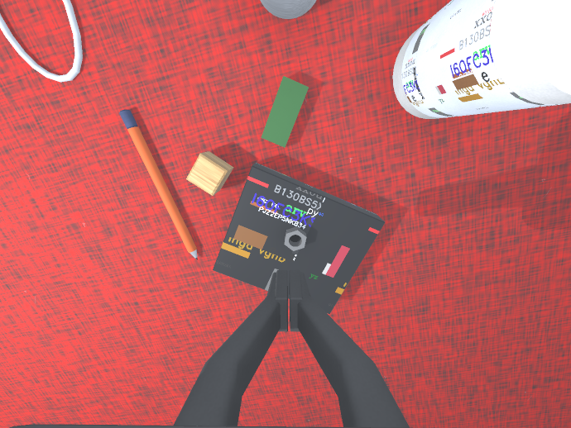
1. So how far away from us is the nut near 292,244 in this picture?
That's 7.5 inches.
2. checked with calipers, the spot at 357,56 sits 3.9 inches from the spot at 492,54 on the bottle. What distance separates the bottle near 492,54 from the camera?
3.7 inches.
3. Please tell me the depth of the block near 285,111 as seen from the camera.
That's 6.8 inches.
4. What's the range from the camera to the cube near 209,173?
7 inches.
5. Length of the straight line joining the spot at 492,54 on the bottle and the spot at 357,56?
It comes to 3.9 inches.
